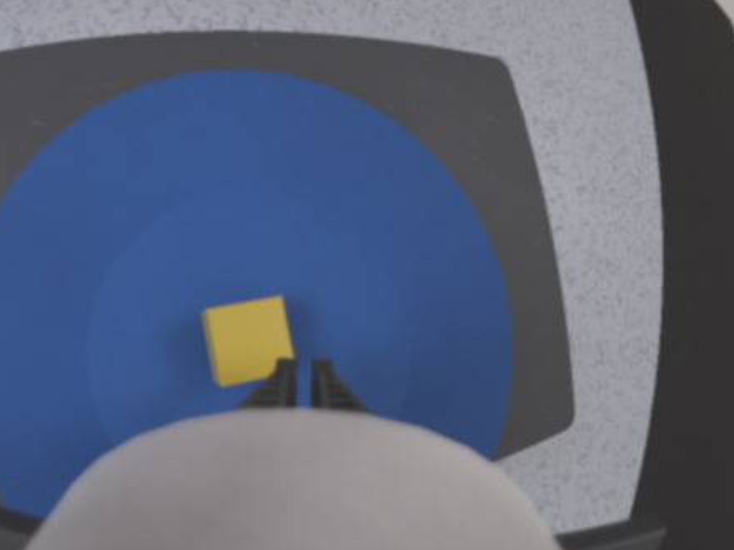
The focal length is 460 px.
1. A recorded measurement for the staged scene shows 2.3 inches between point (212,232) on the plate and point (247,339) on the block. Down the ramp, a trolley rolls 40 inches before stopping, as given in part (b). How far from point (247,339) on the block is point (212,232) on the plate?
2.3 inches
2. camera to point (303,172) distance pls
Roughly 8.7 inches
